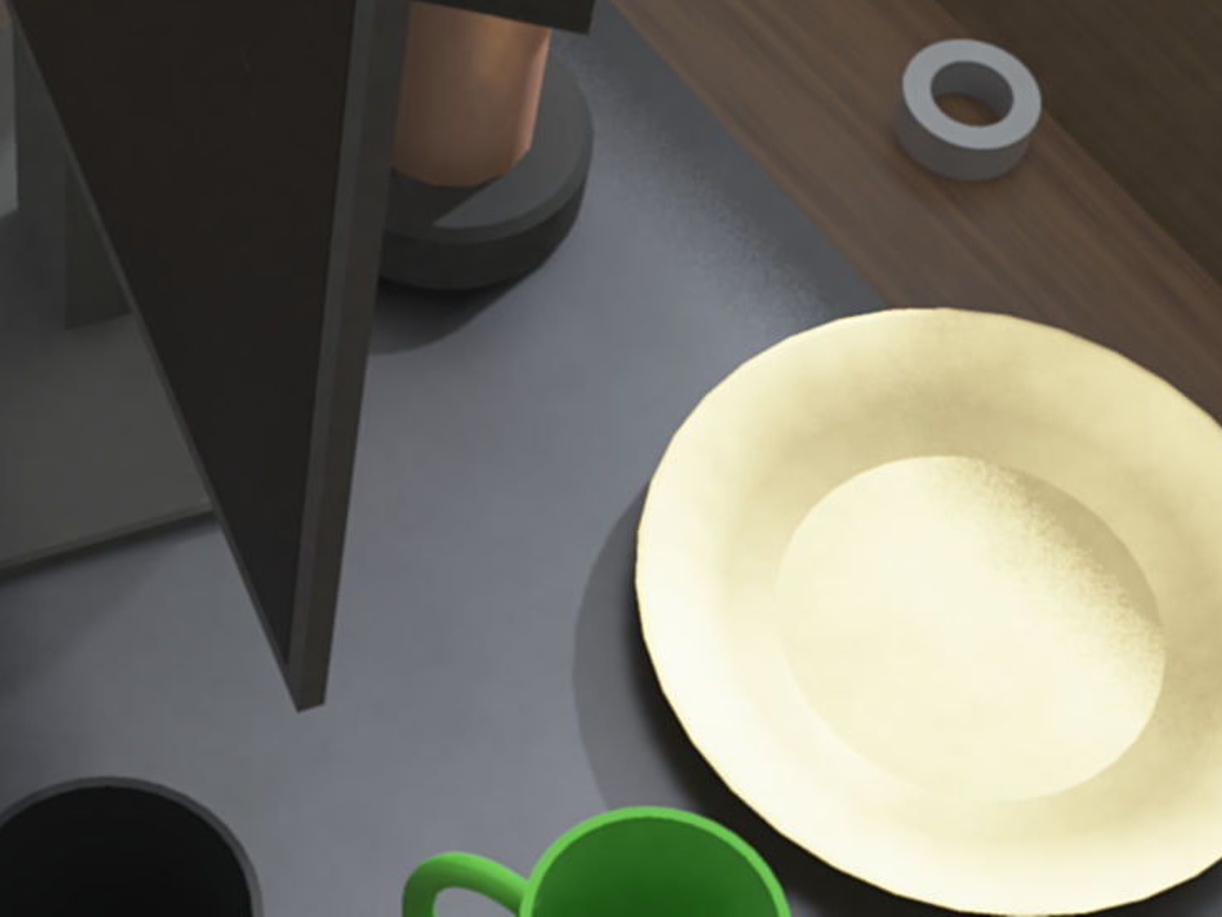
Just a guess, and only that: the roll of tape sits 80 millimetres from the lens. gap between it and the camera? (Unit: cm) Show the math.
True span ≈ 5.1 cm
Endpoints: (900, 88), (1031, 131)
Apparent span = sqrt((1031 - 900)^2 + (131 - 88)^2) = 138 px
Focal length ≈ 3270 px
Depth = focal length * true span / apparent span = 3270 * 5.1 / 138 = 120.8 cm
